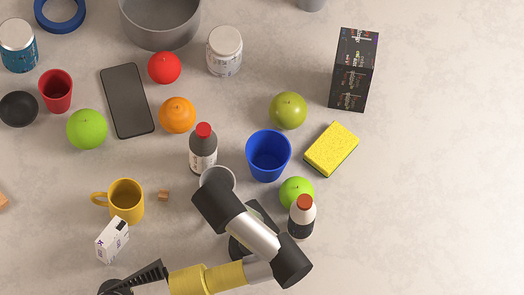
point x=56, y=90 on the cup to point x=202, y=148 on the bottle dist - 0.36 m
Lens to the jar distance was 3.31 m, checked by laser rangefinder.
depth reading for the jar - 3.31 m
